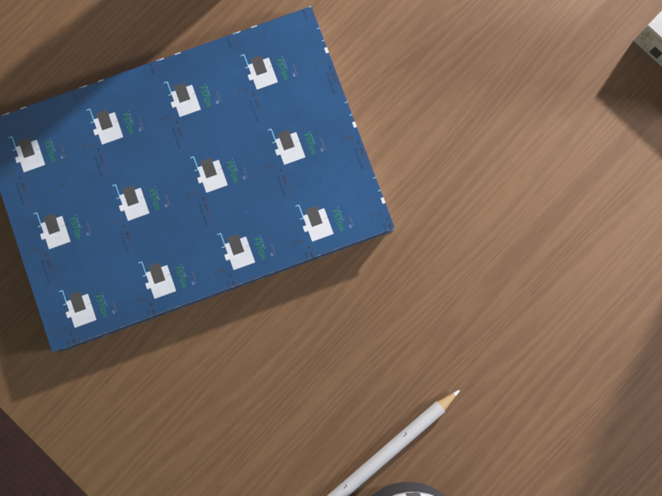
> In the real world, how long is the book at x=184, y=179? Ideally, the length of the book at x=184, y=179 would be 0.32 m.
About 0.241 m.
